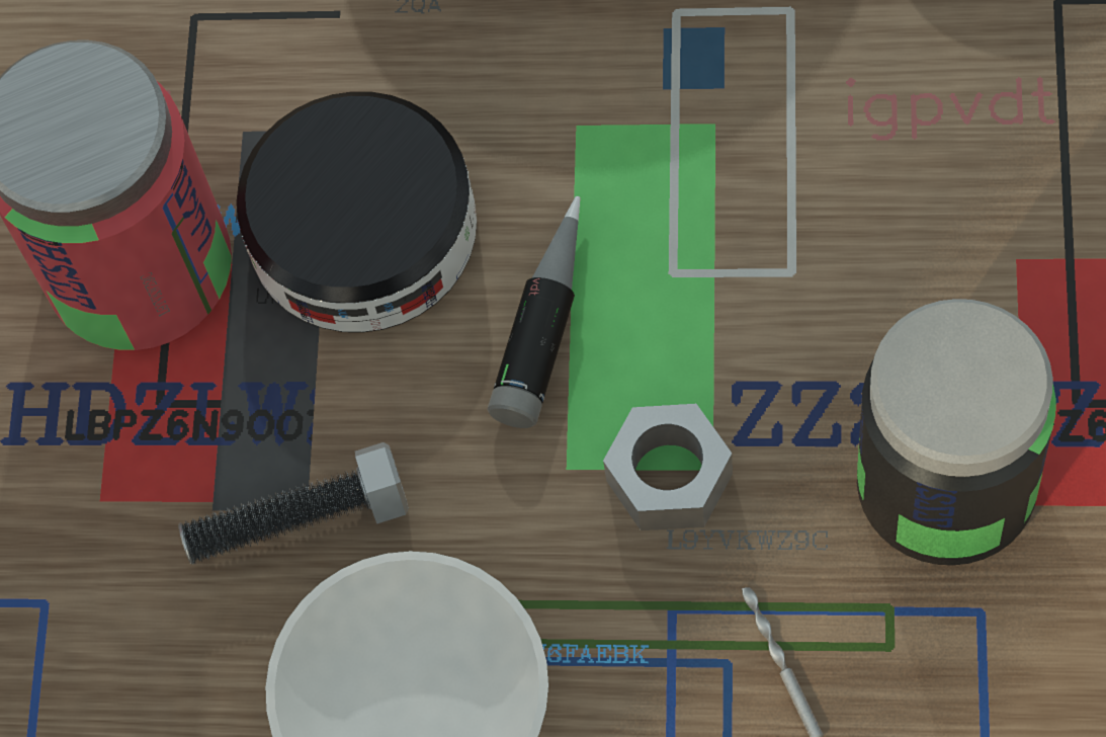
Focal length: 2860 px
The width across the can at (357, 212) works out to 84 mm.
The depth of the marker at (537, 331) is 1018 mm.
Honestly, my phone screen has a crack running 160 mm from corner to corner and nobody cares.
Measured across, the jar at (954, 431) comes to 60 mm.
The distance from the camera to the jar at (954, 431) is 899 mm.
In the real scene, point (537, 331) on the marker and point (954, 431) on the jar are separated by 175 mm, point to point.
